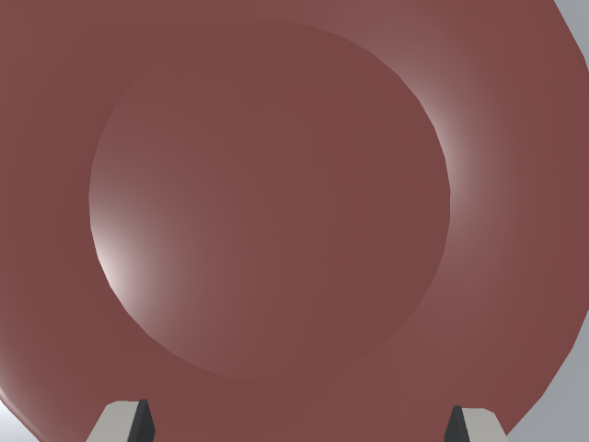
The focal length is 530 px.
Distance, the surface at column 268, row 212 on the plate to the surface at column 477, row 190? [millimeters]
Approx. 73 millimeters
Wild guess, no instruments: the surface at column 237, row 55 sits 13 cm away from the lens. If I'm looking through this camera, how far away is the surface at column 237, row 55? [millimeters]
Approx. 184 millimeters
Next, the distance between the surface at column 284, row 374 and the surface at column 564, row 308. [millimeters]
Approx. 100 millimeters
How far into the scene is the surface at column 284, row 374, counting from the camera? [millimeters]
Approx. 196 millimeters
